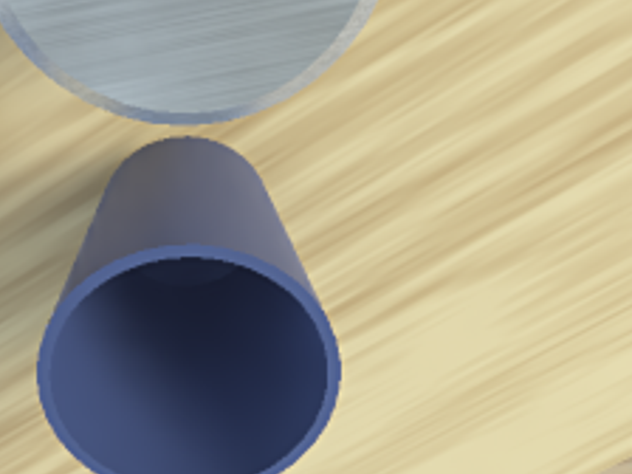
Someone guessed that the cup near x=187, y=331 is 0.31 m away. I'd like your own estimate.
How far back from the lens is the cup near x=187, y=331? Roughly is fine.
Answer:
Roughly 0.34 m.
